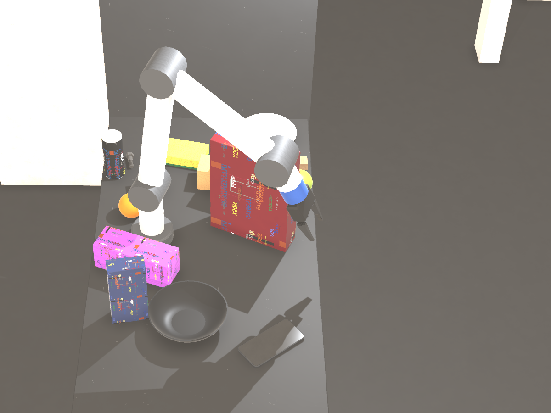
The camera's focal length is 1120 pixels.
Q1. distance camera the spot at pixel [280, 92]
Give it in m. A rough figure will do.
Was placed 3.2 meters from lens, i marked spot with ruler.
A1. 3.2 meters.

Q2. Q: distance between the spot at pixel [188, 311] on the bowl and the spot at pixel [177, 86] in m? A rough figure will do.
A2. 0.6 meters.

